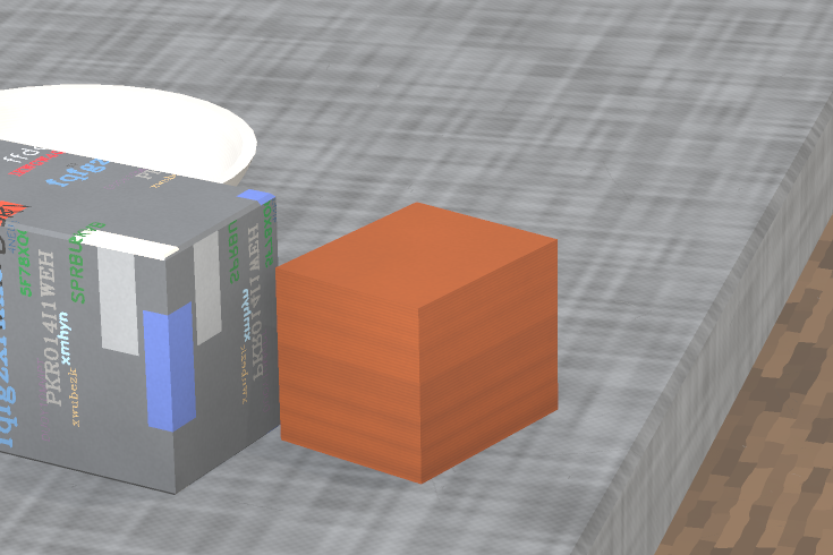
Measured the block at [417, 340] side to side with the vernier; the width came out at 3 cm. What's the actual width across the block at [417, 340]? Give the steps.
True span = 3.0 cm (from the question)
No estimate is needed, so the answer is 3.0 cm.
